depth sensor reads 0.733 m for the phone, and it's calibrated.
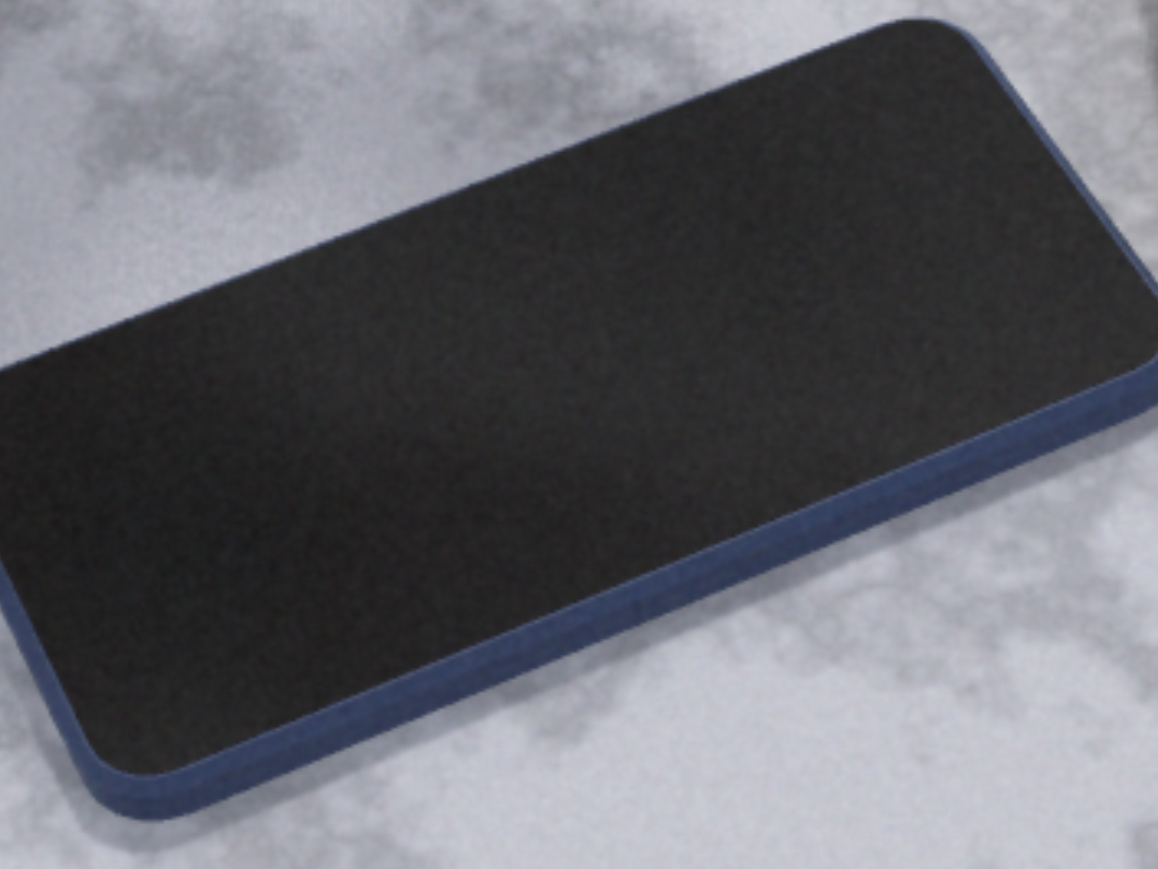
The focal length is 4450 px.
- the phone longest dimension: 0.195 m
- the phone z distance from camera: 0.733 m
